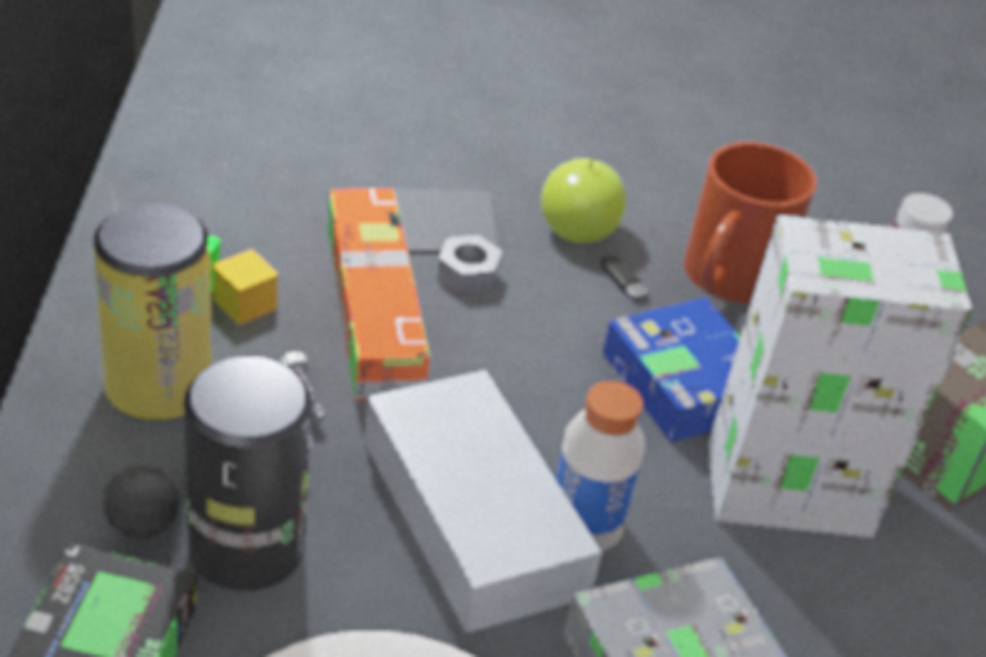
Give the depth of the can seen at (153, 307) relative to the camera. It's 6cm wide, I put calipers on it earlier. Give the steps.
Physical size ≈ 6.0 cm, as given
Opposite edges: (100, 314), (210, 310)
Apparent size = √((210 − 100)² + (314 − 310)²) = 110 px
Focal length ≈ 1530 px
Distance from the camera = focal length × physical size ÷ apparent size = 1530 × 6.0 ÷ 110 = 83.5 cm
